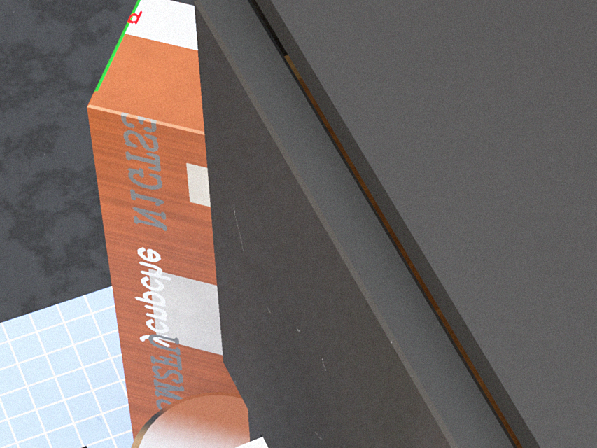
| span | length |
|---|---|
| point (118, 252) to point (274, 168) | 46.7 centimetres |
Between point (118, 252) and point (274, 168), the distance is 46.7 centimetres.
